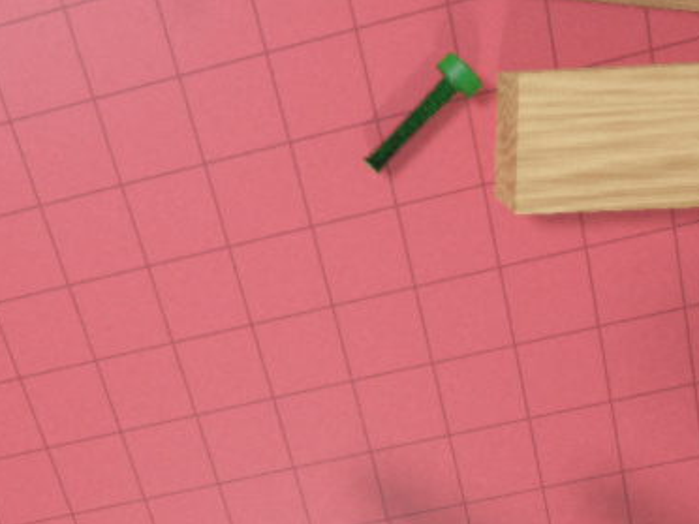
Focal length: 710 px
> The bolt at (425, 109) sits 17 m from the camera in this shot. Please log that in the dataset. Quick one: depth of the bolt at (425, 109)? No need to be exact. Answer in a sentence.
About 17cm, going by the photo. Is 17 m a typo?
